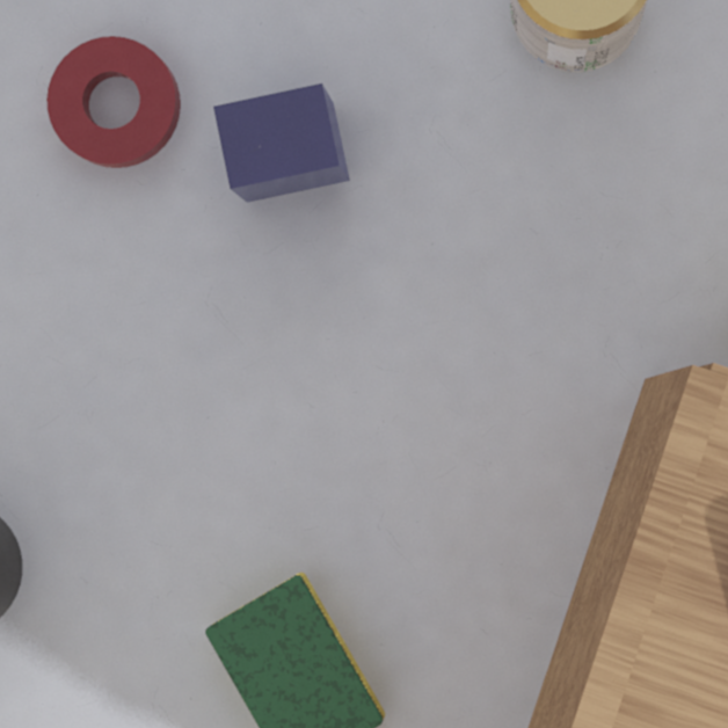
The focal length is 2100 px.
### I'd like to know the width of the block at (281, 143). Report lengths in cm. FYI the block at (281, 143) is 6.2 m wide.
It looks closer to 6.2 centimeters, so I'd double-check that 6.2 m.

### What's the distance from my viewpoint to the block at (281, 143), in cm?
Close to 111 centimeters.

